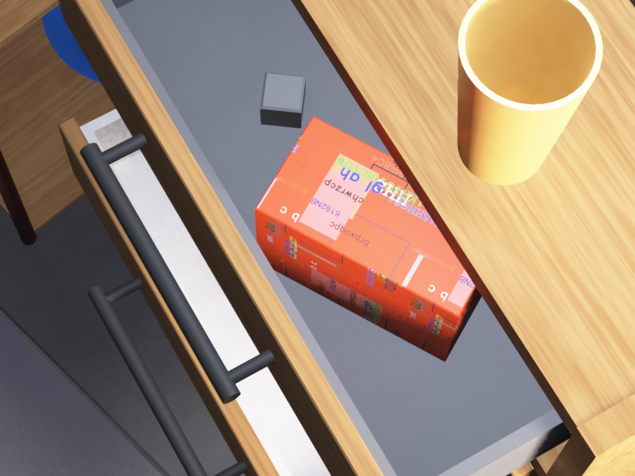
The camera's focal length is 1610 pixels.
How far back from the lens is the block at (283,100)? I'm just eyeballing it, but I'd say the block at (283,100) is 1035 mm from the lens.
~926 mm

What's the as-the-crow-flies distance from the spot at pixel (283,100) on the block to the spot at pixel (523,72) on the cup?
~172 mm

